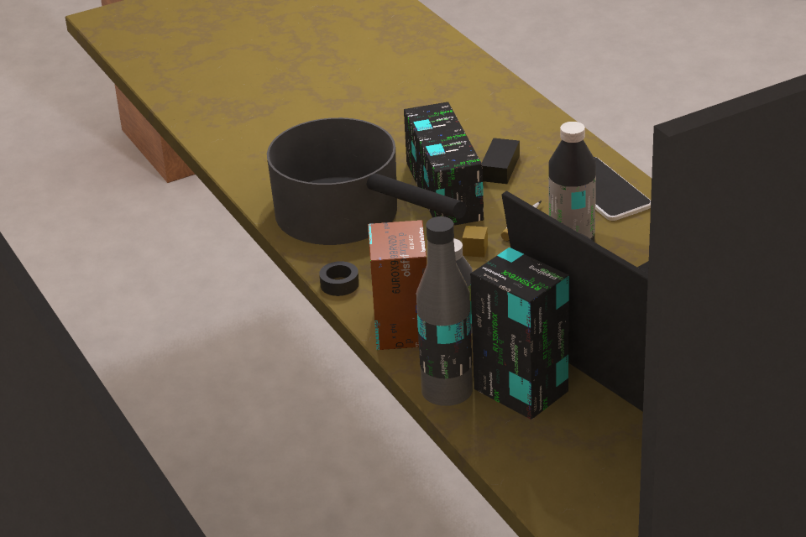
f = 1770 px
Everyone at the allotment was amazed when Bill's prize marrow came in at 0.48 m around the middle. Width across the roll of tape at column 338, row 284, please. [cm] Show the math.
Depth ≈ 222.2 cm
Edge pixels: (319, 280), (358, 276)
Span in the image = sqrt((358 - 319)^2 + (280 - 276)^2) = 39 px
True span = depth * span in the image / focal length = 222.2 * 39 / 1770 = 4.9 cm
